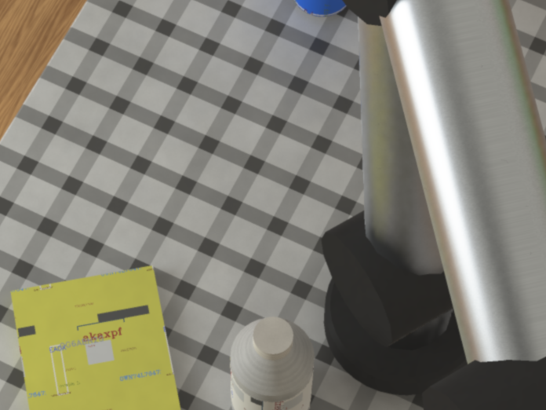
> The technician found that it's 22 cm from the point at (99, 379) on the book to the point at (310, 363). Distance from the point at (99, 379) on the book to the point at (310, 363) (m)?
0.22
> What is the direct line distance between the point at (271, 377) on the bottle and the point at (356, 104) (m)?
0.371
